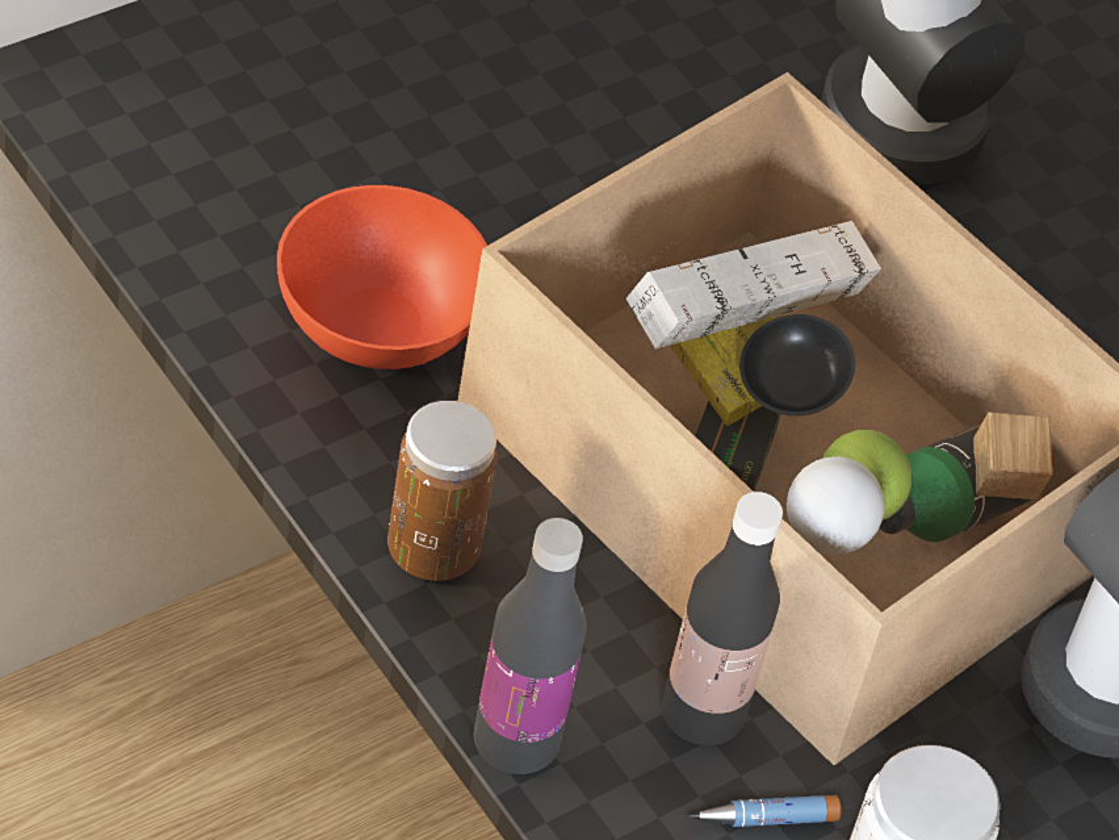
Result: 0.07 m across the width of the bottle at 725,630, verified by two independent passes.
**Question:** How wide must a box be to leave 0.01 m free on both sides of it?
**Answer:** 0.09 m

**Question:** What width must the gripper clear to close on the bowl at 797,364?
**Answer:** 0.1 m

